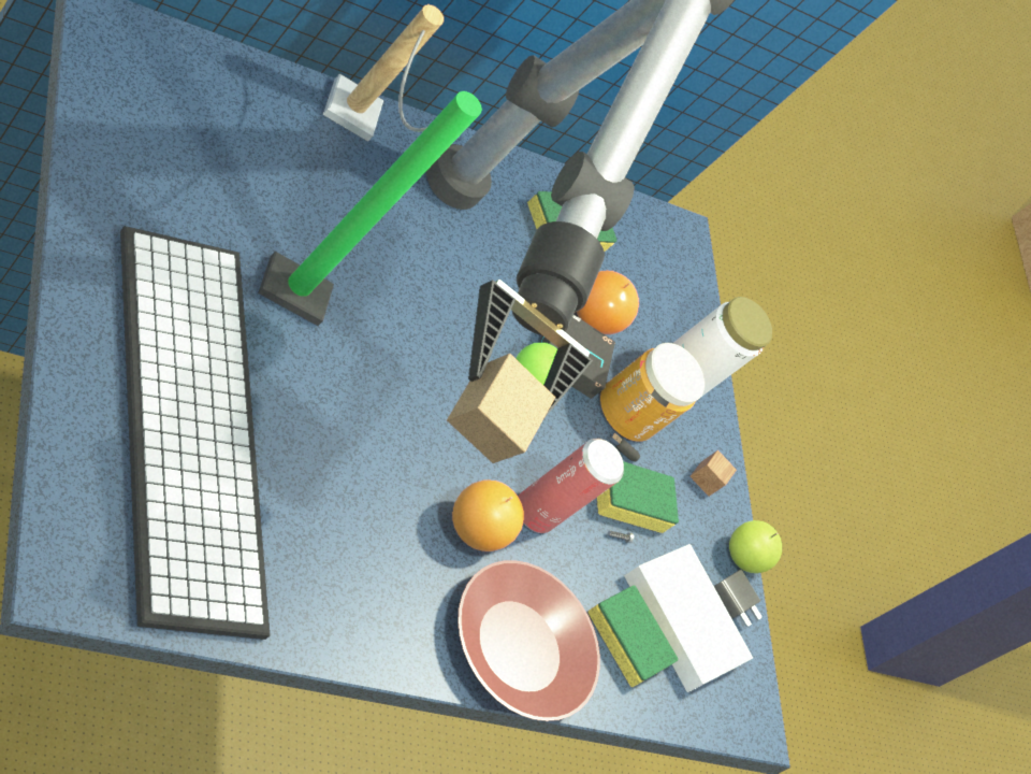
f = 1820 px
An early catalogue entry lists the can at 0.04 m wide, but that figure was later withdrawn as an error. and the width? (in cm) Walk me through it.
Depth ~ 193.1 cm
Endpoints: (555, 466), (584, 505)
Size in pixels = sqrt((584 - 555)**2 + (505 - 466)**2) = 49 px
Physical size = depth * size in pixels / focal length = 193.1 * 49 / 1820 = 5.2 cm
